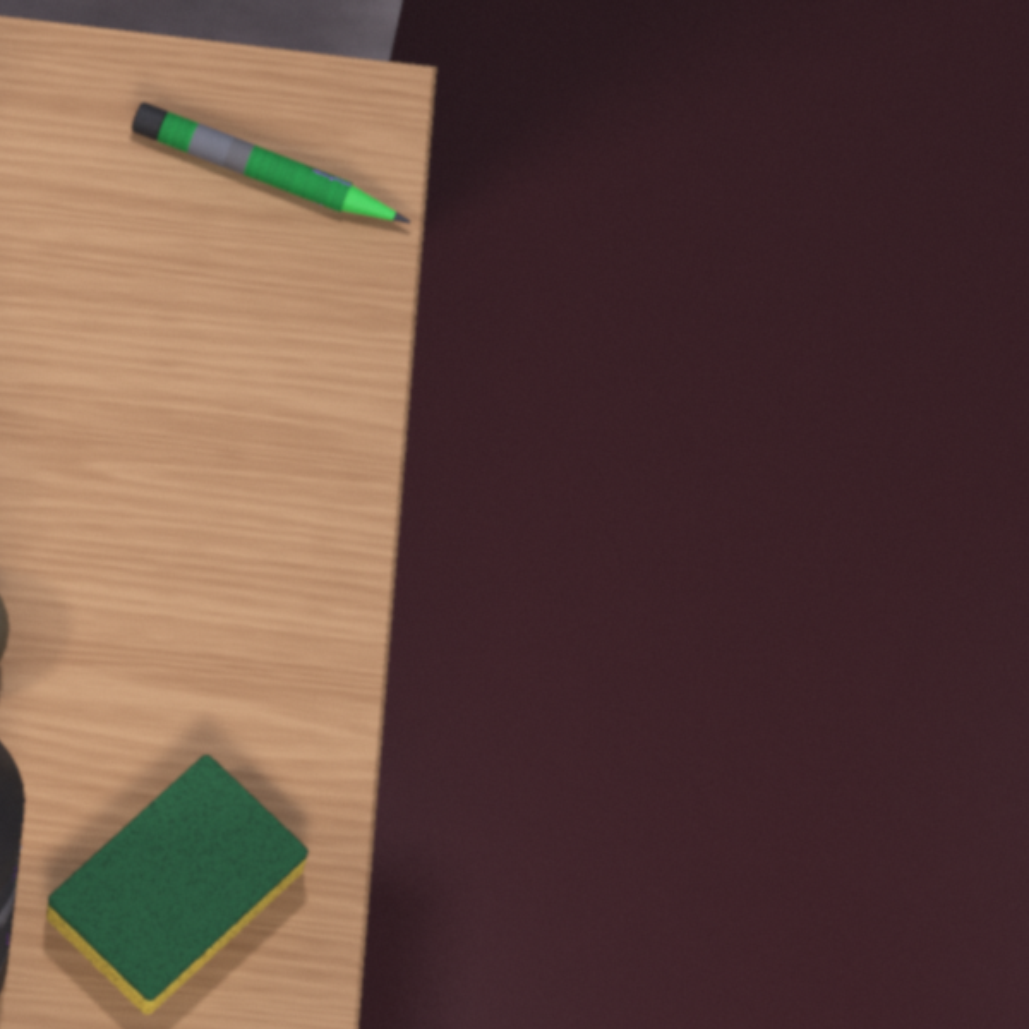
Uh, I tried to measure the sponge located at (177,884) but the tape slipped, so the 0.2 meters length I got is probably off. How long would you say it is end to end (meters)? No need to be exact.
approx. 0.1 meters
